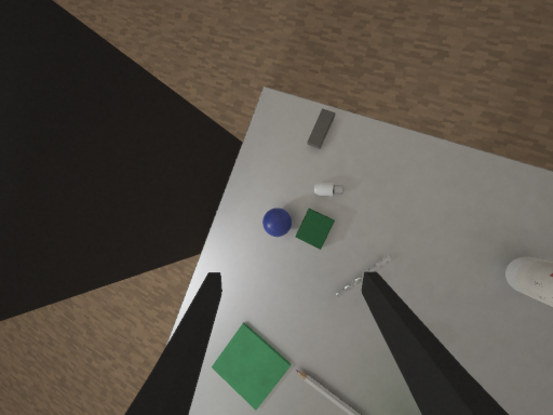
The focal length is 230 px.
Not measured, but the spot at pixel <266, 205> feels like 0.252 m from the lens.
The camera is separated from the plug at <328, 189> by 0.3 m.
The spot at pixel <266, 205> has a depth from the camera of 0.338 m.
